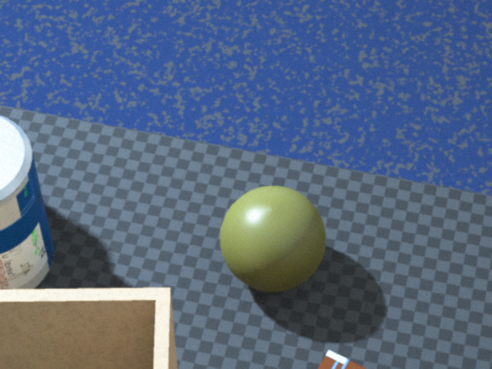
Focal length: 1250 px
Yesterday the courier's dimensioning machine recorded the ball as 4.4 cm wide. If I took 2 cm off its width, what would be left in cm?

It works out to 2.4 cm.

